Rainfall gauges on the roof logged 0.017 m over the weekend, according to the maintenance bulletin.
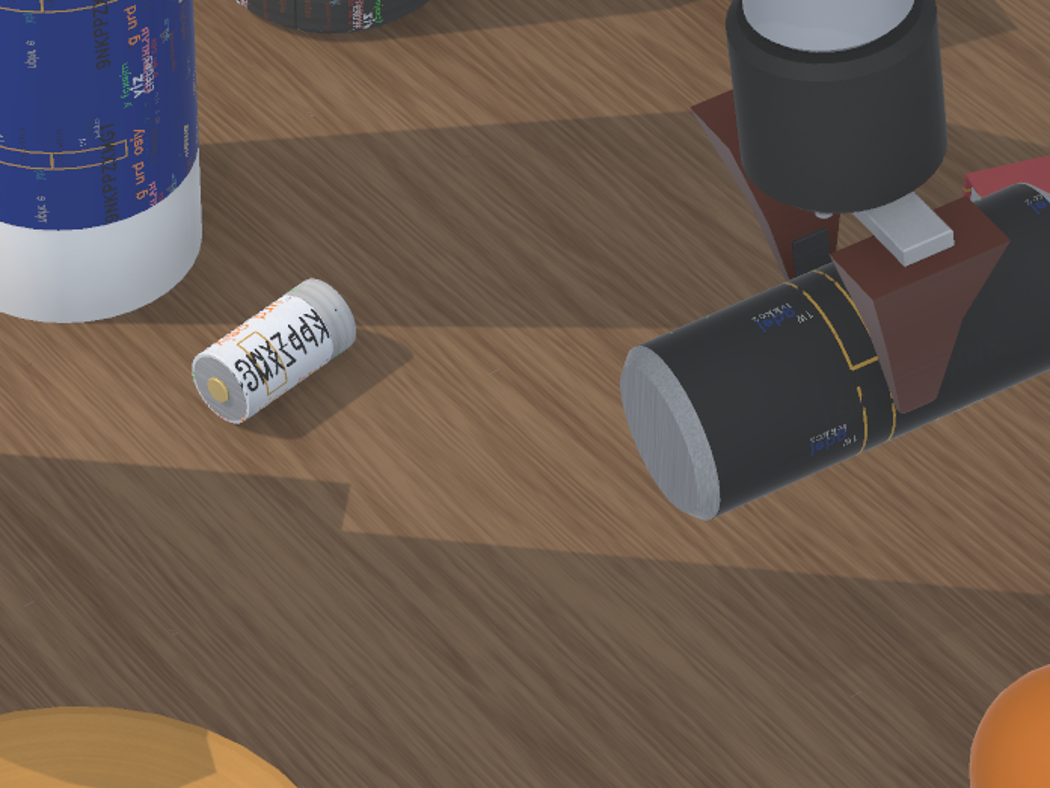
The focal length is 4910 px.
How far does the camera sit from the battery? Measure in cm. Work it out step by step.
True size ≈ 5.6 cm
Edges: (204, 400), (344, 300)
Size in the image = √((344 − 204)² + (400 − 300)²) = 172 px
Depth = focal length × true size / size in the image = 4910 × 5.6 / 172 = 159.9 cm
